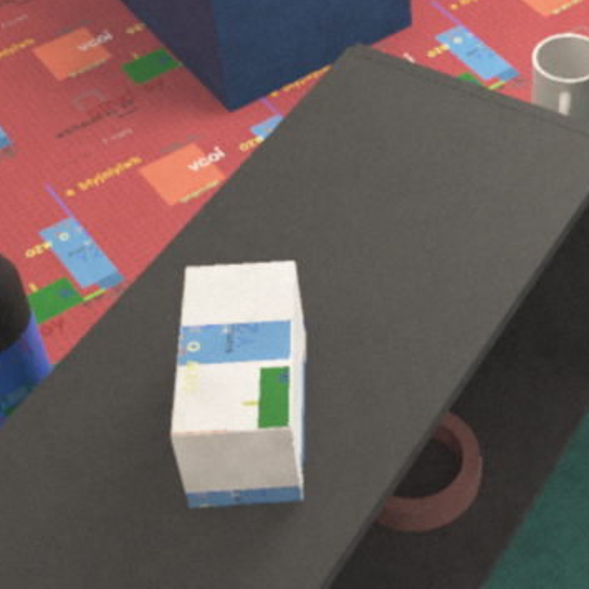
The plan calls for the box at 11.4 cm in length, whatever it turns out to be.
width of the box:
7.3 cm.
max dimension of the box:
13.9 cm.
